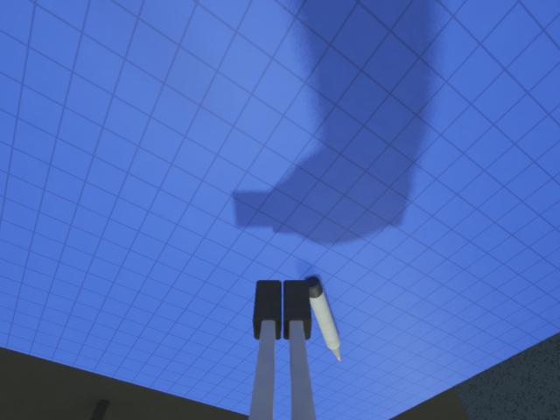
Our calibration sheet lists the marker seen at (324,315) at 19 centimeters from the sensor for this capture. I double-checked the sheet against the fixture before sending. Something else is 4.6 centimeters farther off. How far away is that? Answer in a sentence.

It works out to 23.6 centimeters.

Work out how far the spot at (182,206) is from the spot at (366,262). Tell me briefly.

Straight line: 11.5 centimeters.

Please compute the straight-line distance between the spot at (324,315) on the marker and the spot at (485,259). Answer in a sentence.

I get 10.7 centimeters.

